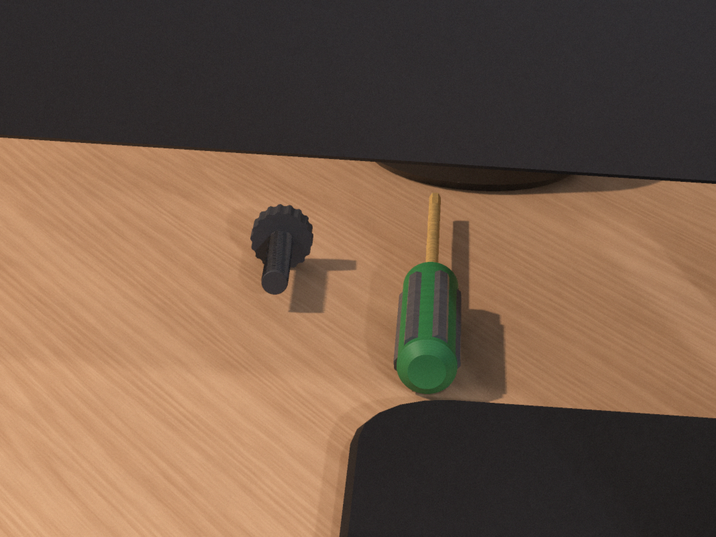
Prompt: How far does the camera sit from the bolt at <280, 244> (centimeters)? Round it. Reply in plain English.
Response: The bolt at <280, 244> has a depth from the camera of 56 cm.

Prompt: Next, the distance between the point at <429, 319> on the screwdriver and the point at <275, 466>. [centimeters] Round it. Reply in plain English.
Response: Straight-line distance, the point at <429, 319> on the screwdriver to the point at <275, 466>: 7 cm.

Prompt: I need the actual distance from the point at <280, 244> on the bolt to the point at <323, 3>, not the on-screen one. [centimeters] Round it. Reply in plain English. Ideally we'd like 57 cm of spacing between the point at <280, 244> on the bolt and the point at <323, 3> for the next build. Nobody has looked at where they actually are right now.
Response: The vector from the point at <280, 244> on the bolt to the point at <323, 3> has a length of 21 cm.

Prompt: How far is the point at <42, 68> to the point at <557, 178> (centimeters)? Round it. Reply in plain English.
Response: A straight line from the point at <42, 68> to the point at <557, 178> would be 32 cm long.

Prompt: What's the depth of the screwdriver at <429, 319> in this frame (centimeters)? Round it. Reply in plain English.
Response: In camera coordinates, the screwdriver at <429, 319> has a depth of 51 cm.

